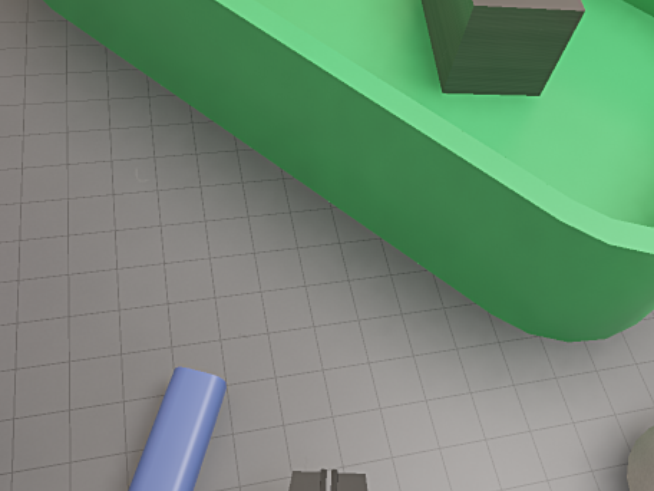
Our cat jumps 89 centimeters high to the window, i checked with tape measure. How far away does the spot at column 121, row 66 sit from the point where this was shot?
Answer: I'd estimate 24 centimeters.
